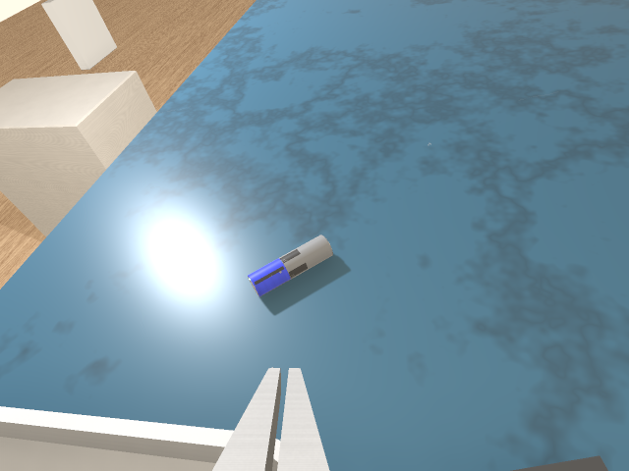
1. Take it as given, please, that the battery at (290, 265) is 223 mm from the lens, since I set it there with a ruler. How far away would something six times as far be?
1338 mm.
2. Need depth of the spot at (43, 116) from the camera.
1067 mm.
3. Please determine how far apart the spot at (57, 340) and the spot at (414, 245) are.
217 mm.
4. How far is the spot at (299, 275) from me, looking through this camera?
233 mm.
